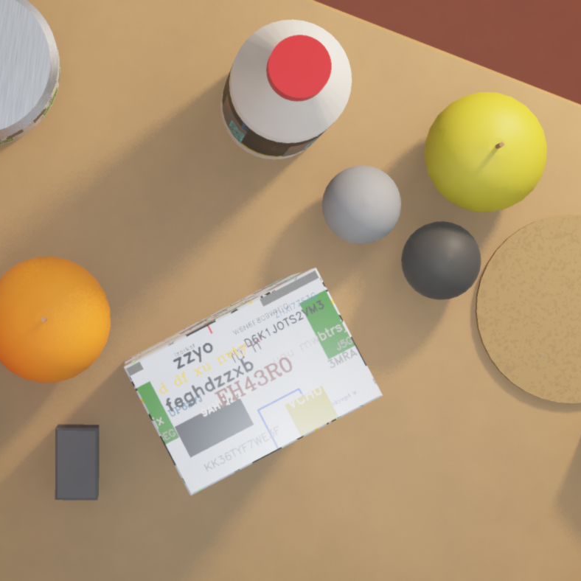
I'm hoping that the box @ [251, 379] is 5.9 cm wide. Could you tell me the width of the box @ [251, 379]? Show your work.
Depth ≈ 75.1 cm
Opposite edges: (216, 311), (286, 445)
Size in the image = √((286 − 216)² + (445 − 311)²) = 151 px
Focal length ≈ 1660 px
Physical size = depth × size in the image / focal length = 75.1 × 151 / 1660 = 6.8 cm
